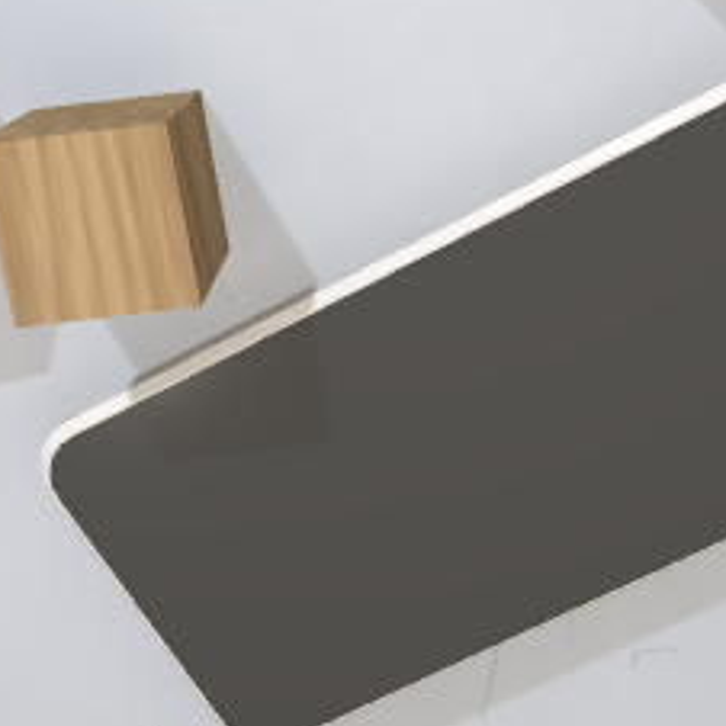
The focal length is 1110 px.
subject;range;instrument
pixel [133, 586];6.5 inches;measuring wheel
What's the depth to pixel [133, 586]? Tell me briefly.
Depth: 6.5 inches.
